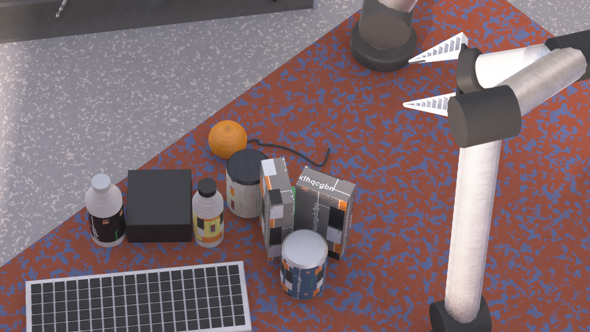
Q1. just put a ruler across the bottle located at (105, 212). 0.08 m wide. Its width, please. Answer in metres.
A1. 0.08 m

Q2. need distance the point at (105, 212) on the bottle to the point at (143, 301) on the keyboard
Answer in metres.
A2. 0.22 m

